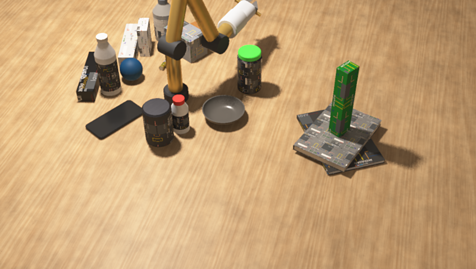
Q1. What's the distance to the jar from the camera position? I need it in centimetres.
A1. around 170 cm

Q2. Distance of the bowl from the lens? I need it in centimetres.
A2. around 172 cm

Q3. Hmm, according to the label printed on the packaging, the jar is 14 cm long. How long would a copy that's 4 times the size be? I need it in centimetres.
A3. 56 cm

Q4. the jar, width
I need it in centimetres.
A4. around 7 cm

